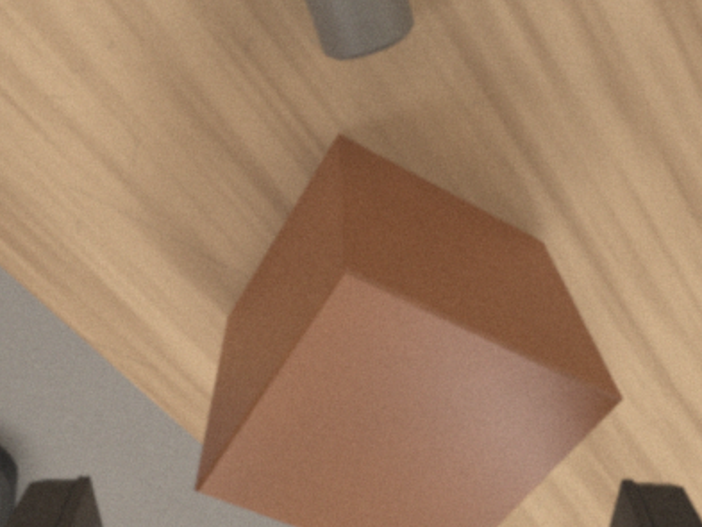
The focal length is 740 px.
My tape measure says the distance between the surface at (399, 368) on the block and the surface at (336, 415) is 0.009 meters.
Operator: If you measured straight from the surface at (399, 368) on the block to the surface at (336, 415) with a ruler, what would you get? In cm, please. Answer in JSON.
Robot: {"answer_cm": 0.9}
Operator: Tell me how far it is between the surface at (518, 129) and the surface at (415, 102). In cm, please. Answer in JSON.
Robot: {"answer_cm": 1.5}
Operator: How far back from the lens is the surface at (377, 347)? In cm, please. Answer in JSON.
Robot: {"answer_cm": 7.5}
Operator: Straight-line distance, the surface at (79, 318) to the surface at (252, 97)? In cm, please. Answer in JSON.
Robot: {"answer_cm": 4.5}
